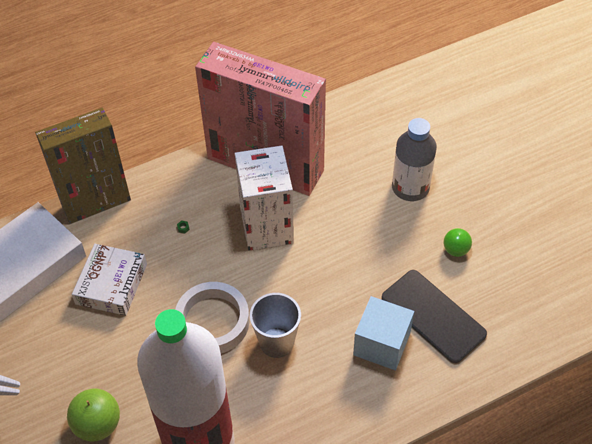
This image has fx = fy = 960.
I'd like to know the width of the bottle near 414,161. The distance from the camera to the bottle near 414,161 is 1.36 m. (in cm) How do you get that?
Depth: about 136.0 cm (your figure)
Edges: (394, 157), (433, 162)
Apparent span = sqrt((433 - 394)^2 + (162 - 157)^2) = 39 px
Real span = depth * apparent span / focal length = 136.0 * 39 / 960 = 5.5 cm
